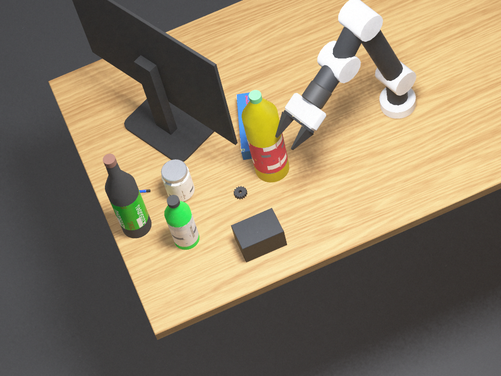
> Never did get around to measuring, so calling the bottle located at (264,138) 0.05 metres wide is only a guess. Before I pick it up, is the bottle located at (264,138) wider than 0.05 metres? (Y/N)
Y
